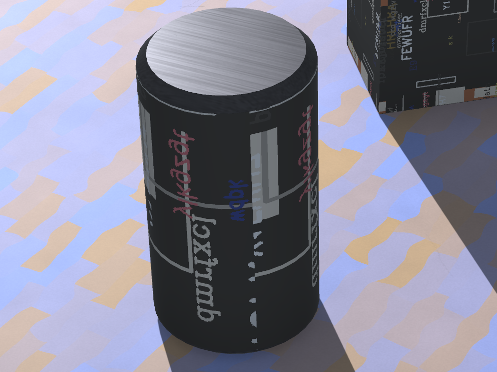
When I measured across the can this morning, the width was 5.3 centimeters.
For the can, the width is 5.3 centimeters.
